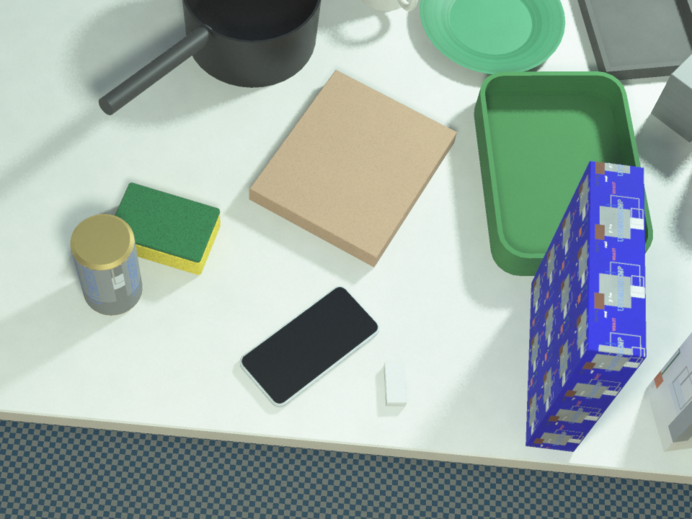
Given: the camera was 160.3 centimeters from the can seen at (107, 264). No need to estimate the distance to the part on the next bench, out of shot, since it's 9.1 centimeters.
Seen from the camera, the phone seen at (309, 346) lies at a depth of 172.8 centimeters.
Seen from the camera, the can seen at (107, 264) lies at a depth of 160.3 centimeters.
